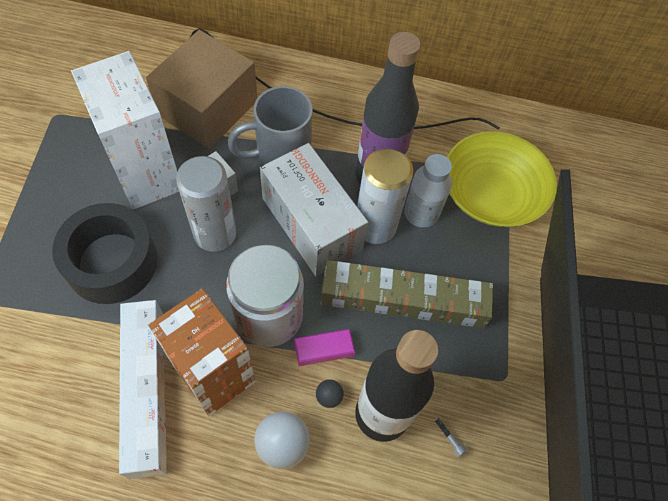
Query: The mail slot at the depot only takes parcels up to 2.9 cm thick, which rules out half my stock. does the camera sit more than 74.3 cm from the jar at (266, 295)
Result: no
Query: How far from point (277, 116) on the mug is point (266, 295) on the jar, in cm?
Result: about 28.4 cm
